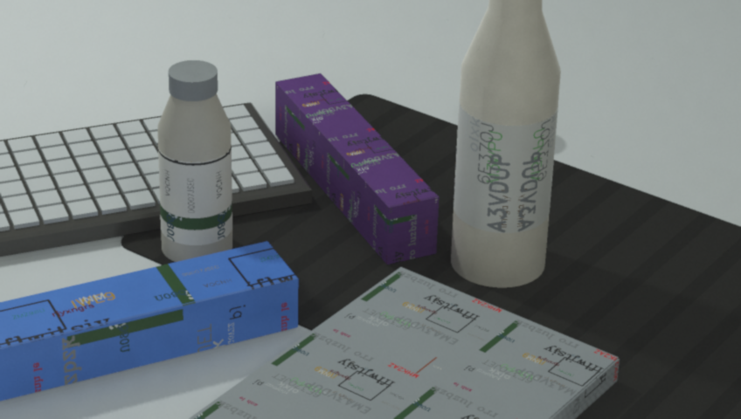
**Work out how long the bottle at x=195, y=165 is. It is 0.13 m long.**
0.13 m

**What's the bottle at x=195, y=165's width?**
0.05 m

